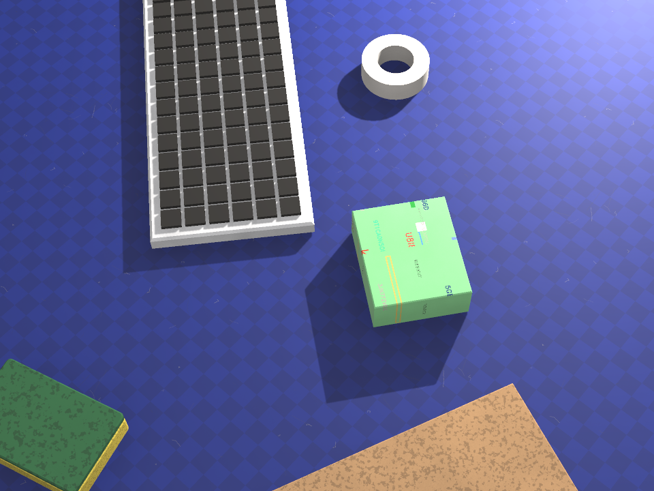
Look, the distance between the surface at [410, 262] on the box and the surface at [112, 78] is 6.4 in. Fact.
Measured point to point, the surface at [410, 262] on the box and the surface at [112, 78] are 6.4 in apart.
